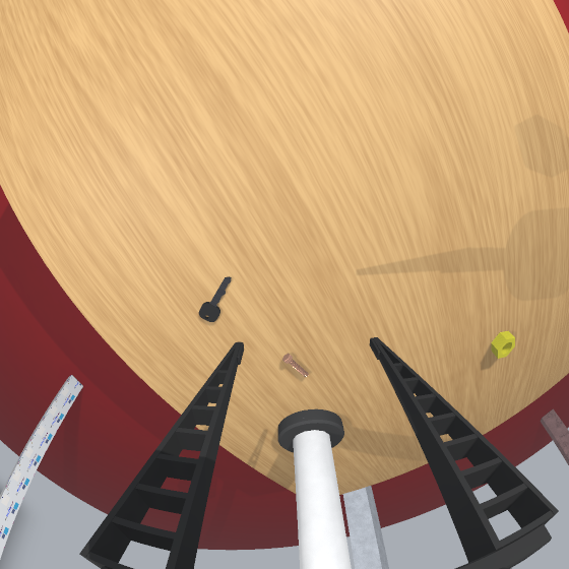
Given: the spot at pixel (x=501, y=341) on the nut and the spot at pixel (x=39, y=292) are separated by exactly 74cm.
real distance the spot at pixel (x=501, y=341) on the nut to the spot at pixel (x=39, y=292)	74cm
